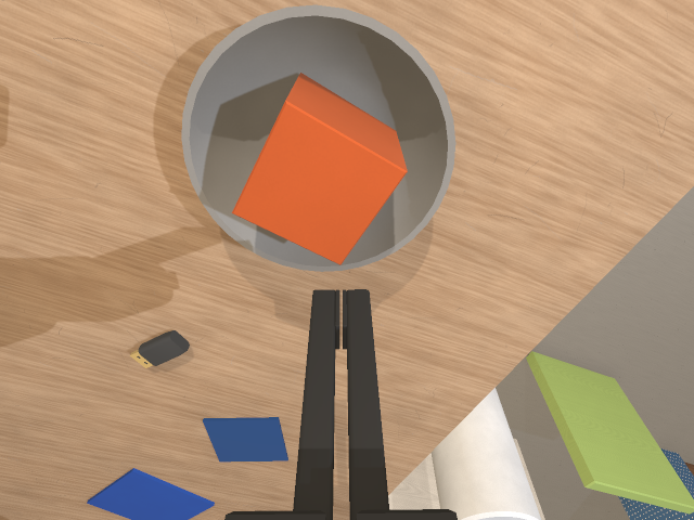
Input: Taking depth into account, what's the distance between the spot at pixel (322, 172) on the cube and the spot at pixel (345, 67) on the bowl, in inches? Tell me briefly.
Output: Roughly 2.1 in.
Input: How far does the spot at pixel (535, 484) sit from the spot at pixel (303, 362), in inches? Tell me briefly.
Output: Just about 88.7 in.
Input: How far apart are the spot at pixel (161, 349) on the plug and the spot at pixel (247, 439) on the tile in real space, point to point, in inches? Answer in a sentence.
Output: I'd say 4.5 in.
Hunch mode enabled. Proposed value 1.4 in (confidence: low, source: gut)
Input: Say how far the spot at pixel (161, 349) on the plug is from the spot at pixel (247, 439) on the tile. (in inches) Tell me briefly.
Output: About 4.5 in.
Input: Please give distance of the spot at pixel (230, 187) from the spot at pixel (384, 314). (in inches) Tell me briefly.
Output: 4.7 in or so.
